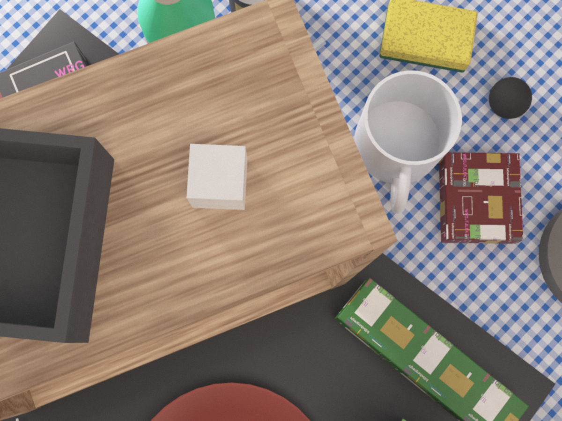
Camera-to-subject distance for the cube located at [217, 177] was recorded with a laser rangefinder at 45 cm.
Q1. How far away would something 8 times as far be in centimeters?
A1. 360 cm

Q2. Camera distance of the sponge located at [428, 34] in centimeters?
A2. 86 cm

